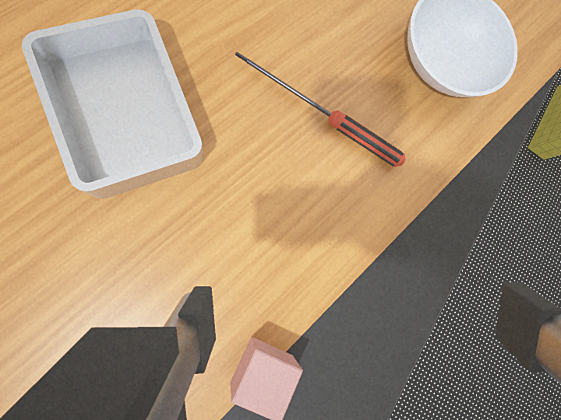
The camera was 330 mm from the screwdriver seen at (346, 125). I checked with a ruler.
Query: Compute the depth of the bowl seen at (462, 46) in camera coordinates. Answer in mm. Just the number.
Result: 384
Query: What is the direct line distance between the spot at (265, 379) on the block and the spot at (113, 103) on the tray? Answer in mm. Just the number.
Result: 281
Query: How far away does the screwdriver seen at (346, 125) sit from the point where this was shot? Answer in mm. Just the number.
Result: 330
